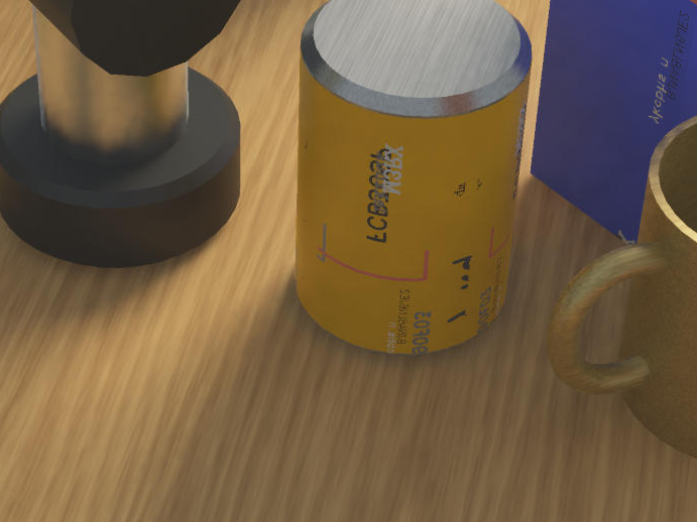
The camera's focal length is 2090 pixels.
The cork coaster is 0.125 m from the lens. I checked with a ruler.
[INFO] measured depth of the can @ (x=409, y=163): 0.652 m.
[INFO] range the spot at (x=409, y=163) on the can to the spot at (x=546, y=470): 0.11 m.
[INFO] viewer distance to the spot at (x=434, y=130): 0.644 m.
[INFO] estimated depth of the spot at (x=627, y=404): 0.698 m.
